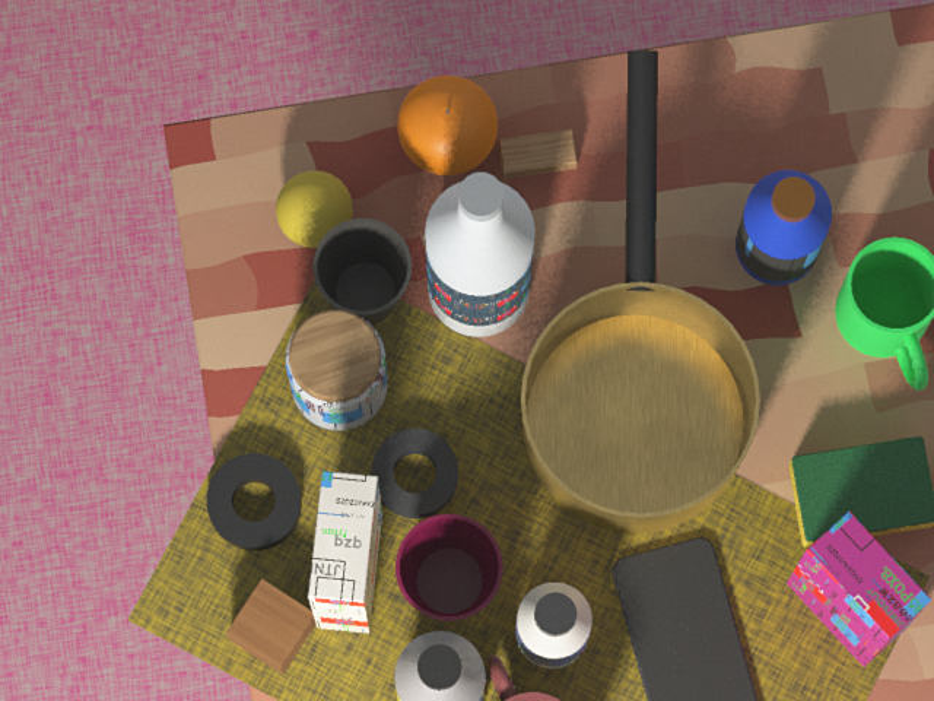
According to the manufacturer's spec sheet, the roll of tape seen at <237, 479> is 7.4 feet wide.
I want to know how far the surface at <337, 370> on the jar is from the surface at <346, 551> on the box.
0.5 feet
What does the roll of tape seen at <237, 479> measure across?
It looks closer to 0.2 feet, so I'd double-check that 7.4 feet.
